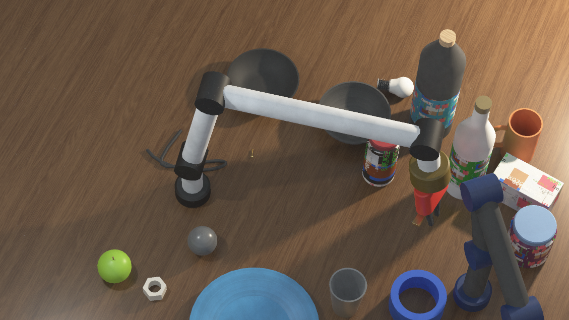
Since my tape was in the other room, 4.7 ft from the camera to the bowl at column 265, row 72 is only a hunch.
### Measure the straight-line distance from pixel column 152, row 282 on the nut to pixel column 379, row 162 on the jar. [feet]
1.6

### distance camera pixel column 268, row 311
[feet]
9.7

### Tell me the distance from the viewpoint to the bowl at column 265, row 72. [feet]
10.6

